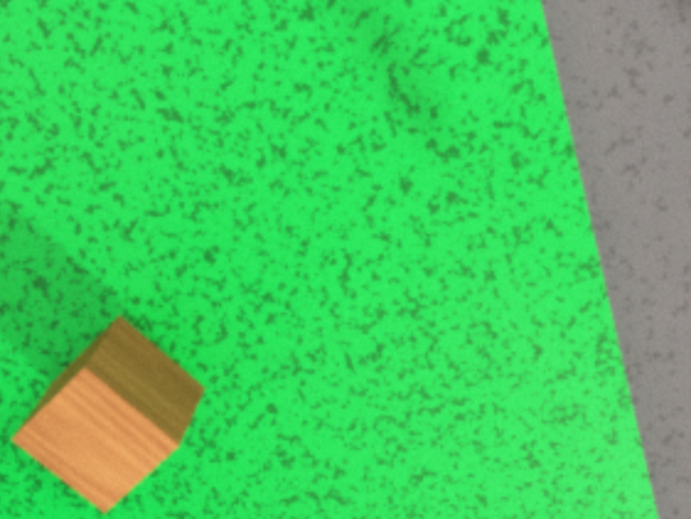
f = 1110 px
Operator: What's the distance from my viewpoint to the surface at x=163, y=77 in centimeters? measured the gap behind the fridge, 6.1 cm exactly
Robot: about 19.7 cm
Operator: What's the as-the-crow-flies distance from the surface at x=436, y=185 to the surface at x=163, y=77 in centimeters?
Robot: about 5 cm
